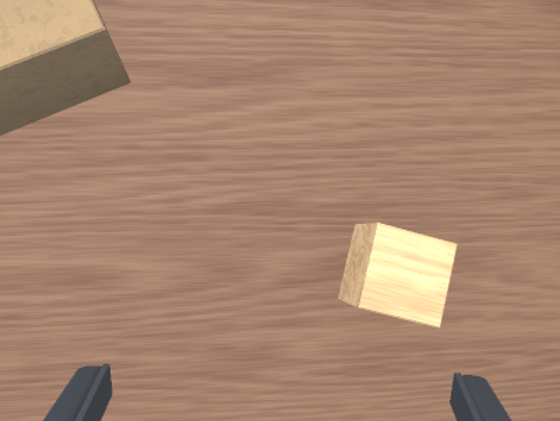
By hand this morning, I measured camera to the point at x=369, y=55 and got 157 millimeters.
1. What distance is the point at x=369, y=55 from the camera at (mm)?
157 millimeters
